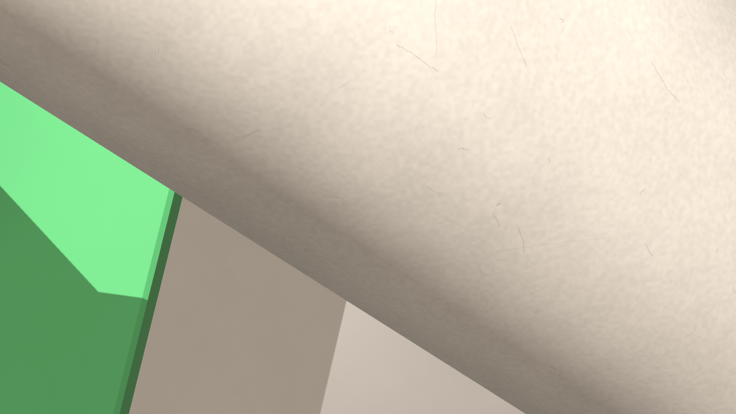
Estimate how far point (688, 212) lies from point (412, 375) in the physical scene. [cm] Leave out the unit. 128.9
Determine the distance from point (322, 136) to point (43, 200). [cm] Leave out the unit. 44.4
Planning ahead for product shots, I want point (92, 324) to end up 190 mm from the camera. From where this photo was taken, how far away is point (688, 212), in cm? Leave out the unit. 18.2
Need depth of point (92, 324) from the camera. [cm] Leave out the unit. 58.8
